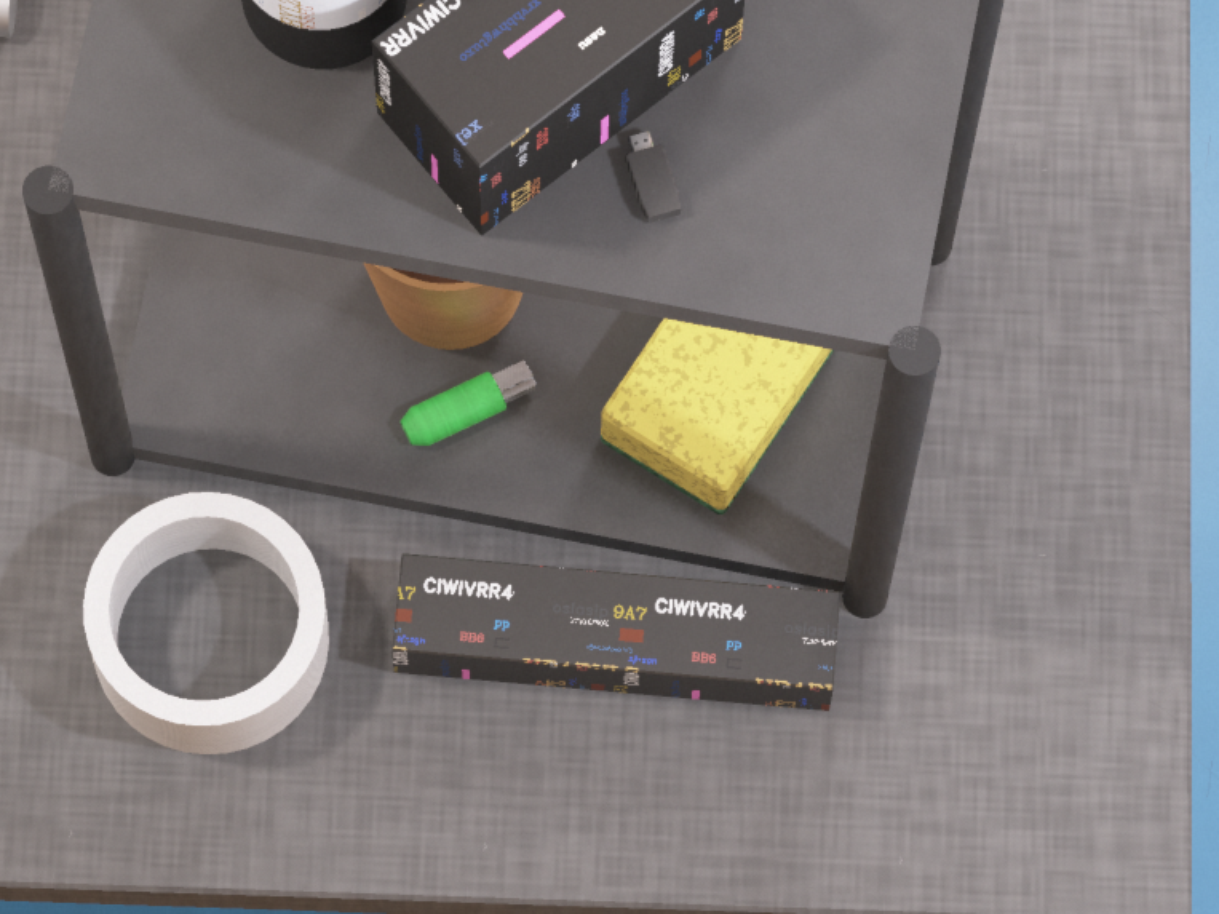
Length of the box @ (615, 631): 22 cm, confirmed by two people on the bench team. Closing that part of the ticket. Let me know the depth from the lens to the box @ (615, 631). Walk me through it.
Physical span = 22.0 cm (as stated)
Opposite edges: (396, 612), (834, 651)
Apparent span = sqrt((834 - 396)^2 + (651 - 612)^2) = 440 px
Focal length ≈ 5780 px
Distance from the camera = focal length * physical span / apparent span = 5780 * 22.0 / 440 = 289.0 cm
